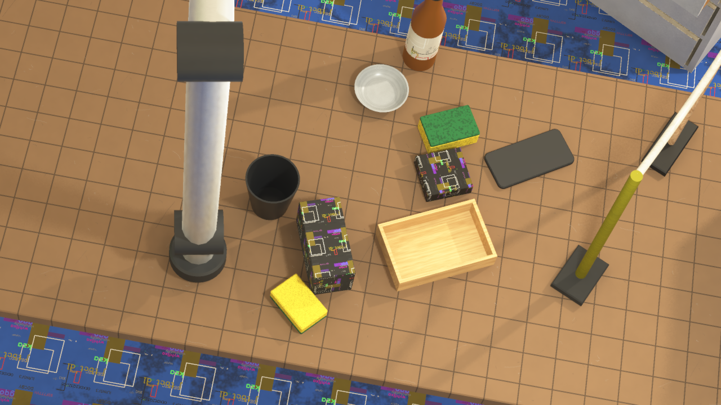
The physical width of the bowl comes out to 0.1 metres.
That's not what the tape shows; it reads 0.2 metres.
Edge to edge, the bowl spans 0.2 metres.
